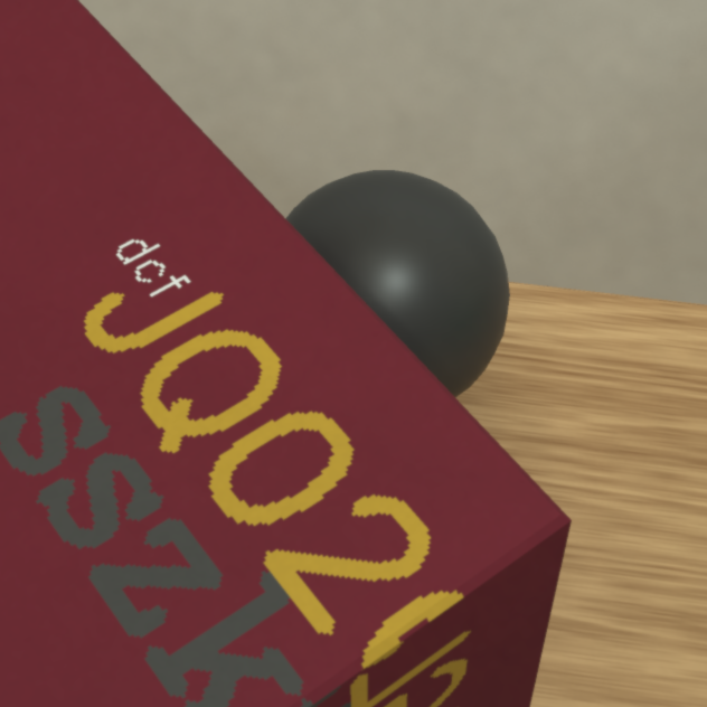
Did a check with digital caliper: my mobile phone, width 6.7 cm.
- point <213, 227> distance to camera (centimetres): 16
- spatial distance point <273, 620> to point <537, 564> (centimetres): 3
